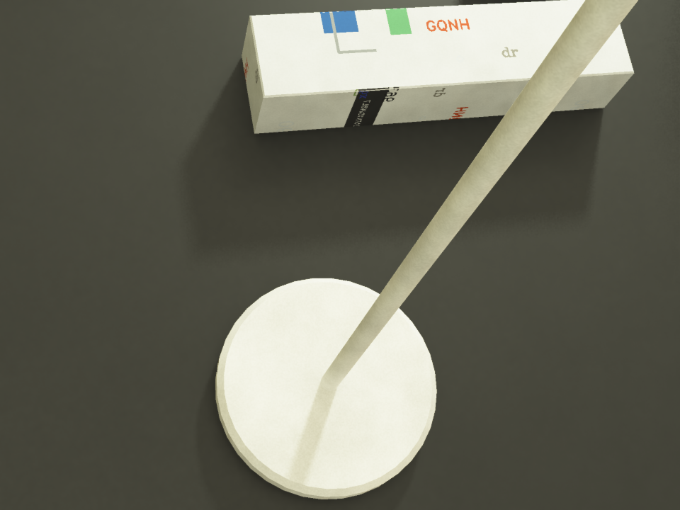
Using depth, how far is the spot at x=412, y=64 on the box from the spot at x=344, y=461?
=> approx. 19.4 cm
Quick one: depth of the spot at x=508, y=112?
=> approx. 25.4 cm
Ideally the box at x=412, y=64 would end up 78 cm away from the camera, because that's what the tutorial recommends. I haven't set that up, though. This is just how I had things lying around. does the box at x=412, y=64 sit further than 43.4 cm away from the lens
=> yes
